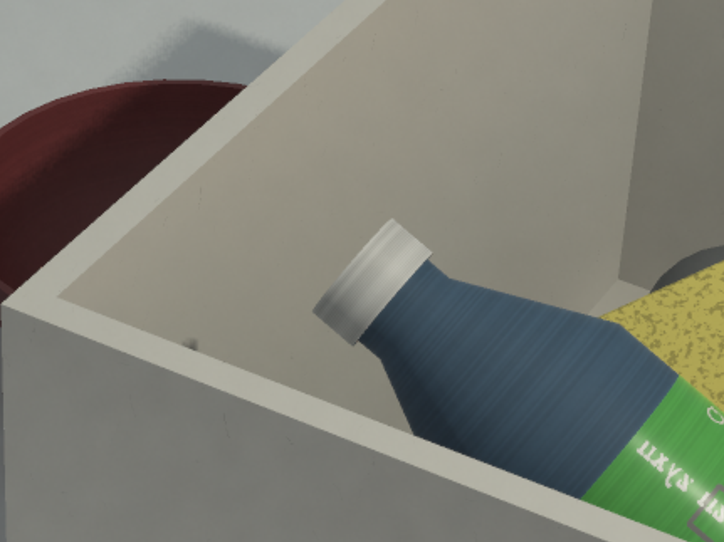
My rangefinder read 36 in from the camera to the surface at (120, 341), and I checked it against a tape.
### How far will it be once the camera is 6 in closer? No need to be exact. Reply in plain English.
It works out to 30 in.

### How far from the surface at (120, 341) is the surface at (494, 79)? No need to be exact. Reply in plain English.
I get 12 in.

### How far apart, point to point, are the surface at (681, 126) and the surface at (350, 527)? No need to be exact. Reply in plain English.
Straight line: 19 in.

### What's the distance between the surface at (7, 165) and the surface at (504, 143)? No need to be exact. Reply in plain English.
I get 10 in.

